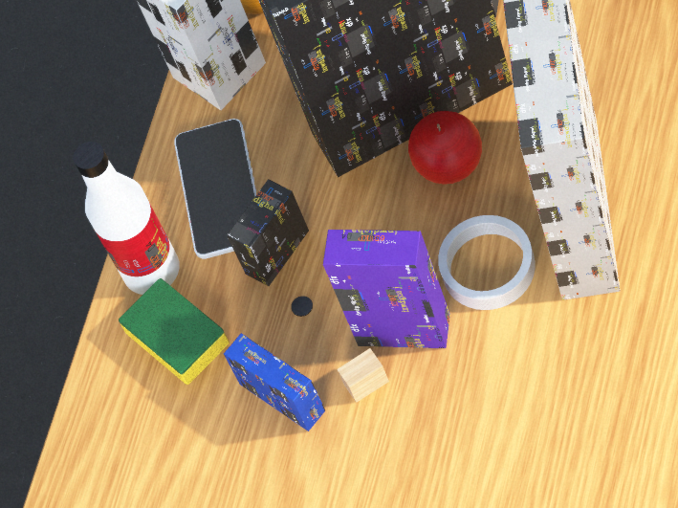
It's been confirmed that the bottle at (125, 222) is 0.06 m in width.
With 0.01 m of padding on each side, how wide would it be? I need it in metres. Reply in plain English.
That would be 0.08 m.

